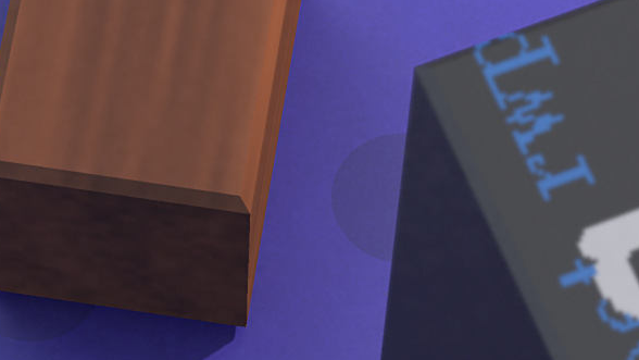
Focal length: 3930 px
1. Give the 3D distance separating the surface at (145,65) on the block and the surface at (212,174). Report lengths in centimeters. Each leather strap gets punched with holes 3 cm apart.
1.6 cm.
